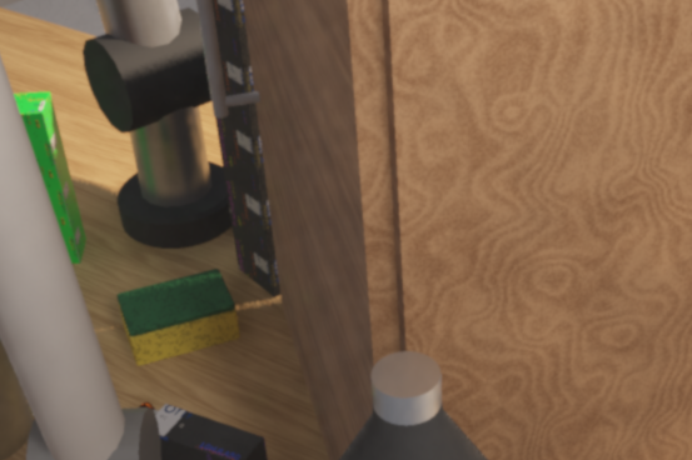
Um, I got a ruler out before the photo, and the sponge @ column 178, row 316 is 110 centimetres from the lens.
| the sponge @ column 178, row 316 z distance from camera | 110 centimetres |
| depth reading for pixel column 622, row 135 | 58.2 centimetres |
